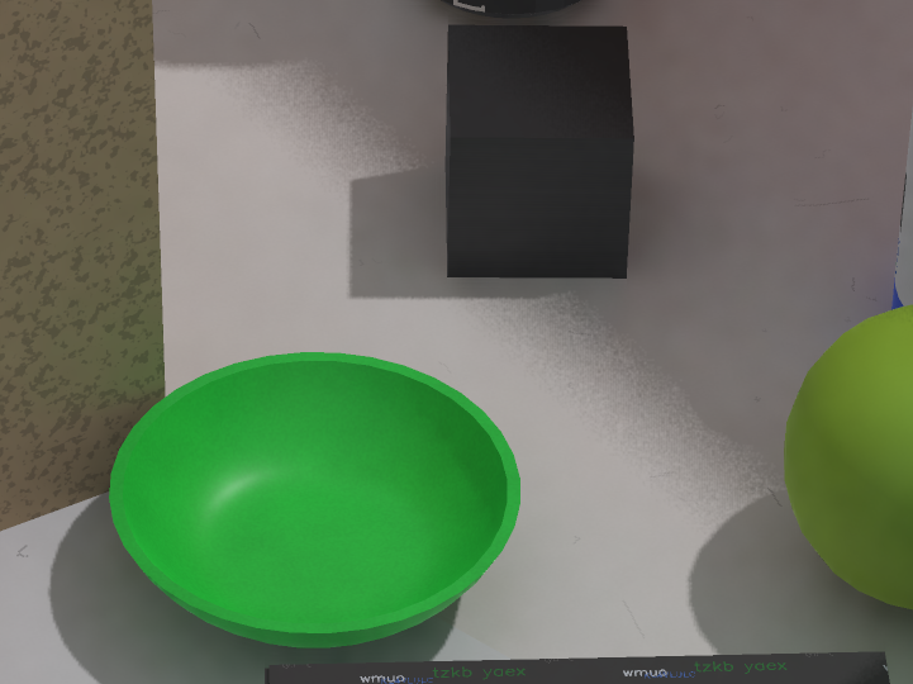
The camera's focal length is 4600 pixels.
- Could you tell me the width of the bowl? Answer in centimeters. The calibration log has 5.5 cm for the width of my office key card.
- 9.1 cm
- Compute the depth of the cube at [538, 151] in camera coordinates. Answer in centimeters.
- 109.7 cm
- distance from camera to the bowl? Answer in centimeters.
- 105.6 cm
